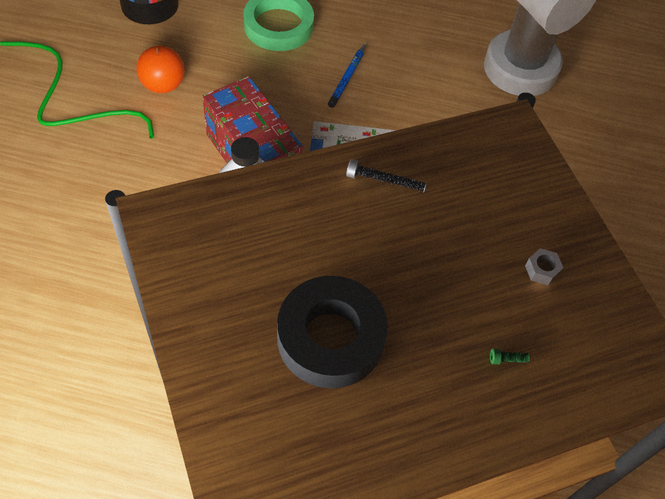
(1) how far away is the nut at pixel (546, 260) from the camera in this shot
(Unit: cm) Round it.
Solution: 51 cm
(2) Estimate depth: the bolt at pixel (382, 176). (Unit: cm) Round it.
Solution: 53 cm
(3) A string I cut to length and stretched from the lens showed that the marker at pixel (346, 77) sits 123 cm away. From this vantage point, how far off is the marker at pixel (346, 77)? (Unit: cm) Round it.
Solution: 123 cm
